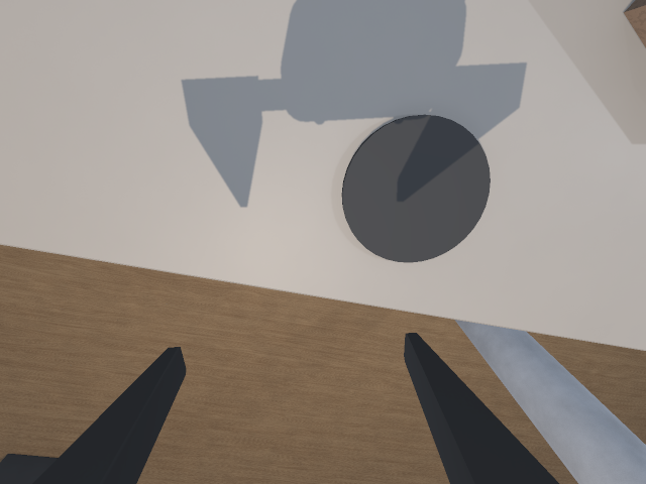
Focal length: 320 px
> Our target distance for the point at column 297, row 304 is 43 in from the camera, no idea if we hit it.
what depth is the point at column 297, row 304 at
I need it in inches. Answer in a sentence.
That's 38.1 in.
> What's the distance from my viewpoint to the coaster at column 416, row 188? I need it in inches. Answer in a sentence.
The coaster at column 416, row 188 sits about 7.6 in away.
